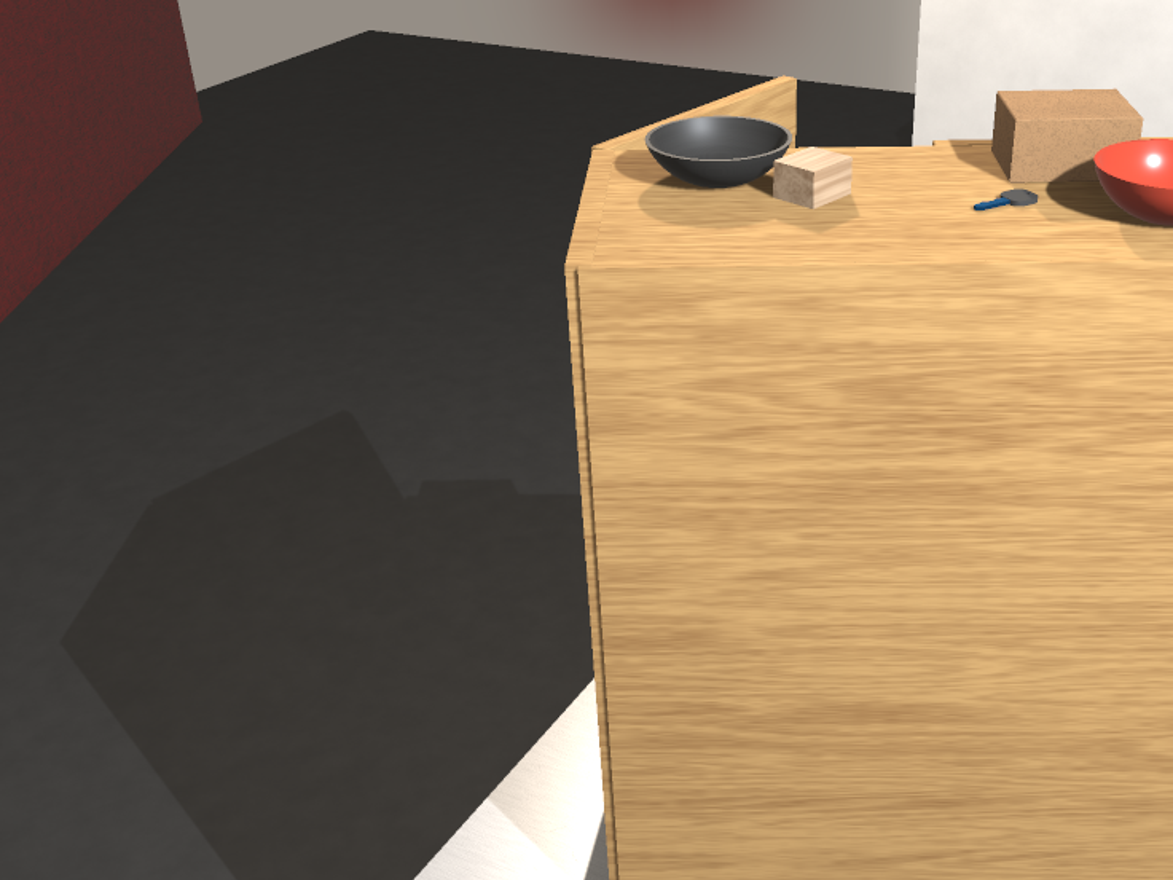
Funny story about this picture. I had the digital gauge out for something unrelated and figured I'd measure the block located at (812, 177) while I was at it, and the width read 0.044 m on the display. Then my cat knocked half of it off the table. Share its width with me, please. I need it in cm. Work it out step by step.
True span ~ 4.4 cm (as stated)
No estimate is needed, so the answer is 4.4 cm.
